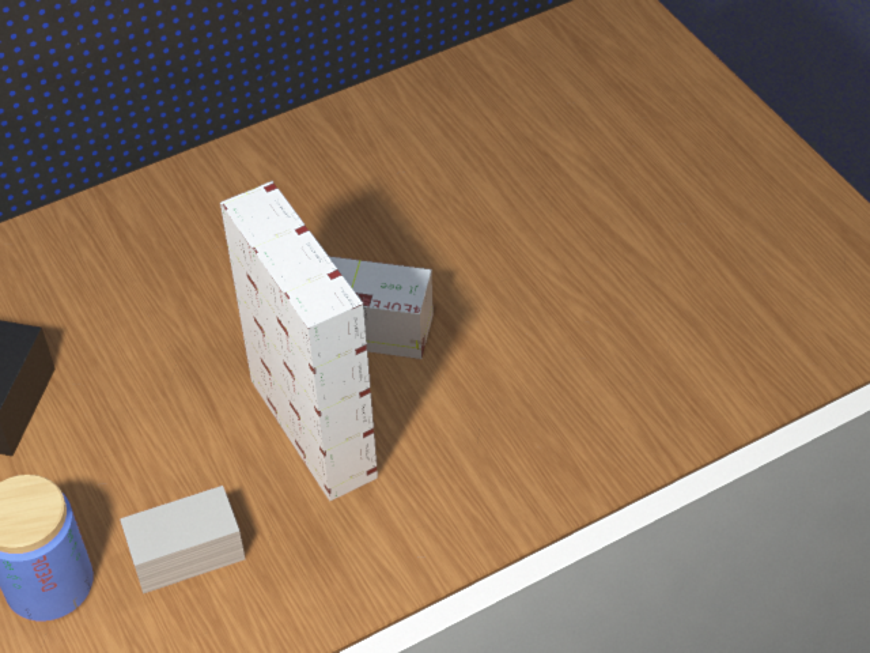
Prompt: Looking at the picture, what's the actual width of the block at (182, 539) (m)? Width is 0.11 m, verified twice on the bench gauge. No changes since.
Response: 0.11 m.

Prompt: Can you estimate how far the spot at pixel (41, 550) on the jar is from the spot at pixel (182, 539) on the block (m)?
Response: 0.15 m.

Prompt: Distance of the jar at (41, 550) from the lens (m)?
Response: 1.57 m.

